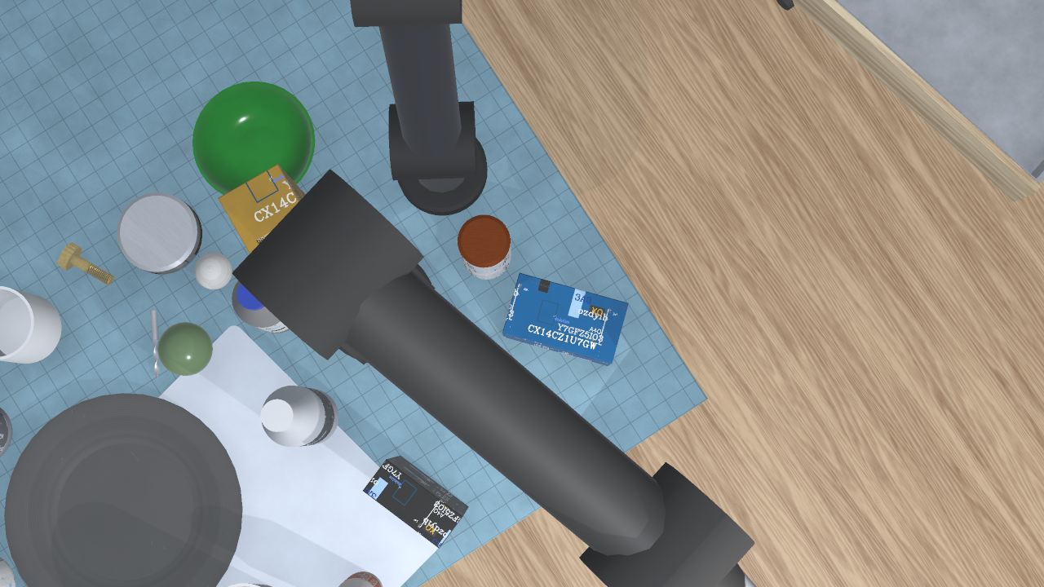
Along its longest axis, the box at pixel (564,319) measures 0.4 feet.
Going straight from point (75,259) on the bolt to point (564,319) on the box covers 1.7 feet.
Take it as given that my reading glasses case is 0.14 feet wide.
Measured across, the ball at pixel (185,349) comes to 0.2 feet.
